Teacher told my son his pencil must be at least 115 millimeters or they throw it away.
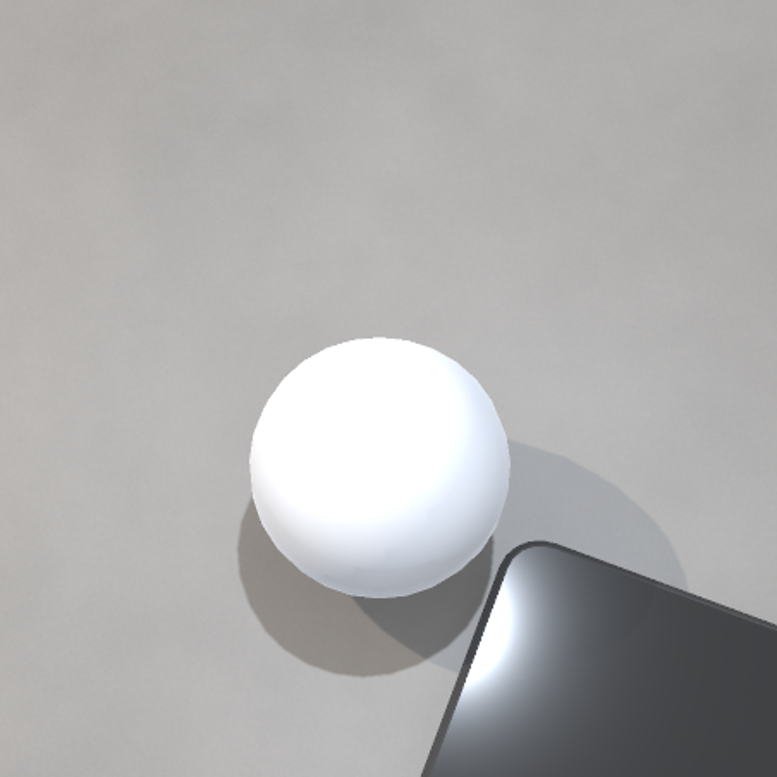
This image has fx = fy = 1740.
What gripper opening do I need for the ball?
In reality, the ball is 55 millimeters wide.
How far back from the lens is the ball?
The z-distance from the camera to the ball is 352 millimeters.
